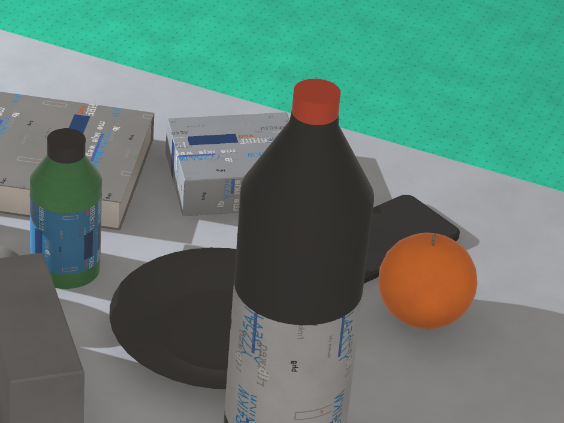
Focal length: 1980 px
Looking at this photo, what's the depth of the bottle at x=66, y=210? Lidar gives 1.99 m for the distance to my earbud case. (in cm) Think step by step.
Actual span ≈ 13.3 cm
Edges: (65, 128), (65, 288)
Span in pixels = 288 - 128 = 160 px
Distance = focal length · actual span / span in pixels = 1980 · 13.3 / 160 = 164.6 cm
